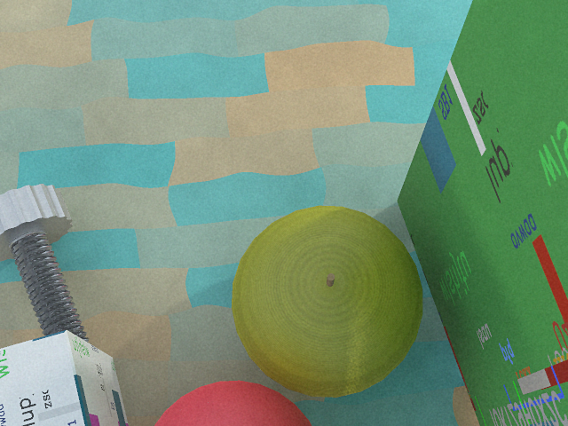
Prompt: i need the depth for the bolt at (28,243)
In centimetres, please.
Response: 35.4cm

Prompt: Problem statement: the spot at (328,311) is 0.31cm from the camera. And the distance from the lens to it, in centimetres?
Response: 0.31cm can't be right. It looks like about 30.6cm.

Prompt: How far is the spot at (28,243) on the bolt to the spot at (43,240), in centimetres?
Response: 0.7cm

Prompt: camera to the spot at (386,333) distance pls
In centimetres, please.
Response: 31.1cm

